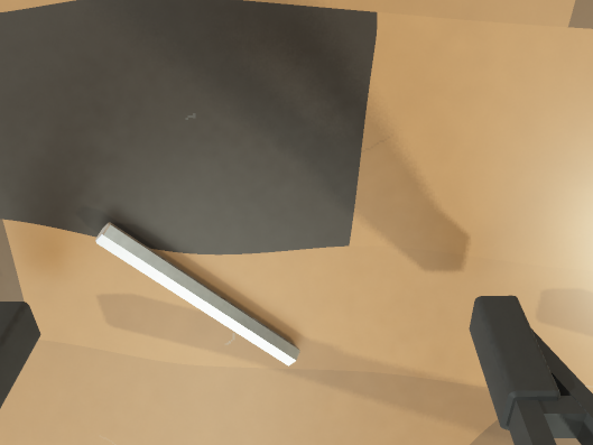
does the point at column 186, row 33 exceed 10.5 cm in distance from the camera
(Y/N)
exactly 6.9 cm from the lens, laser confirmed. N
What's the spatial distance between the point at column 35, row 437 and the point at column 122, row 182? 6.7 cm
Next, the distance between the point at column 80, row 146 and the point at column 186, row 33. 2.2 cm
